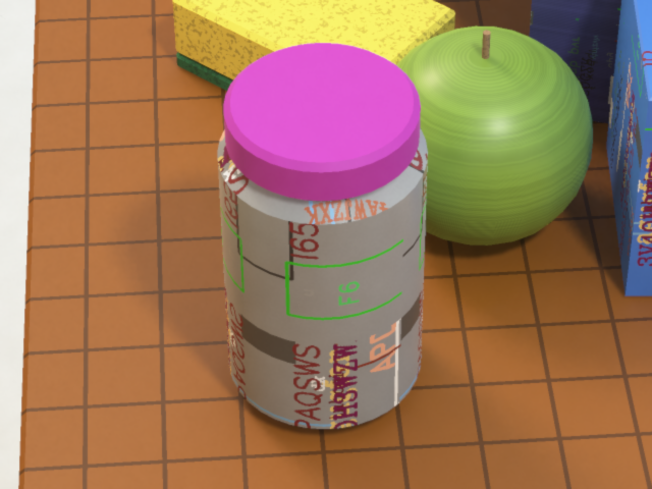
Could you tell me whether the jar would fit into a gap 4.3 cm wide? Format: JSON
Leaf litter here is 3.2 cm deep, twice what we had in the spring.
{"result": false}
